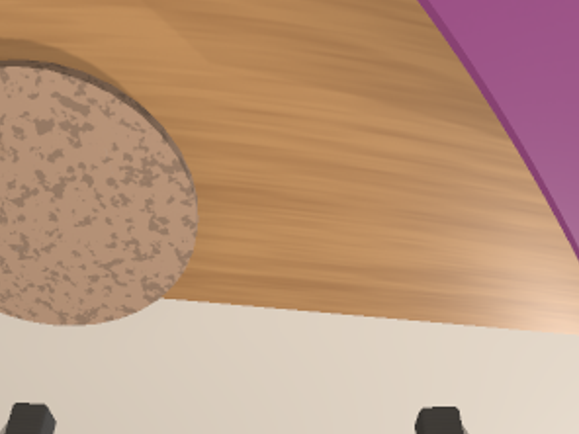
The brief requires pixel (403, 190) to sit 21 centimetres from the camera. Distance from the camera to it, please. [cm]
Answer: About 16 centimetres
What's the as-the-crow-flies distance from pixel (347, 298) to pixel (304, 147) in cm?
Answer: About 6 centimetres
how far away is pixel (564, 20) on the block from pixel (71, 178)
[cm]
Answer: About 12 centimetres
